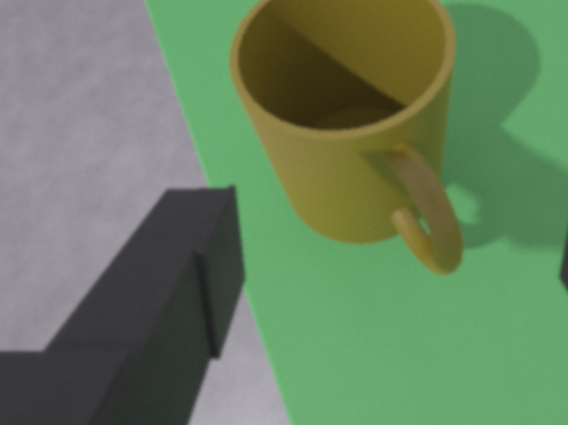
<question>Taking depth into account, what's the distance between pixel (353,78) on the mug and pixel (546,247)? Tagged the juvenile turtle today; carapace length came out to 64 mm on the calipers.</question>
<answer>About 116 mm.</answer>
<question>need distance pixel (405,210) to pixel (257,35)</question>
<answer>Around 90 mm.</answer>
